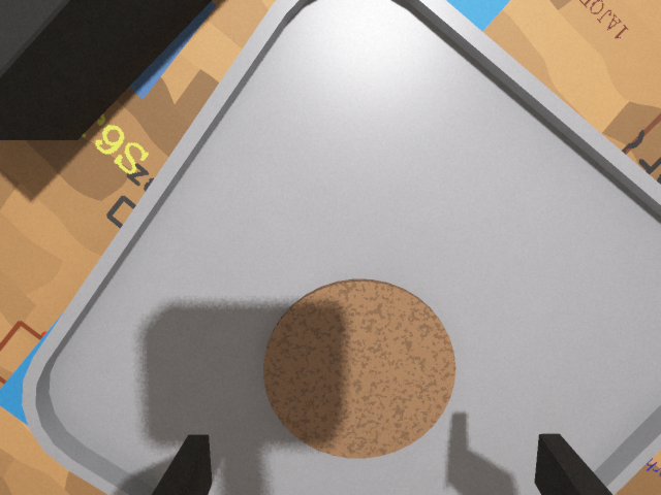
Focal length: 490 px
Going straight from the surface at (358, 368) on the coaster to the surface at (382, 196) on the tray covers 0.08 meters.
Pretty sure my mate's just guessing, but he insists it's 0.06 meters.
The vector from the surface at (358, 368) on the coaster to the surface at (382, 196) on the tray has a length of 0.08 meters.
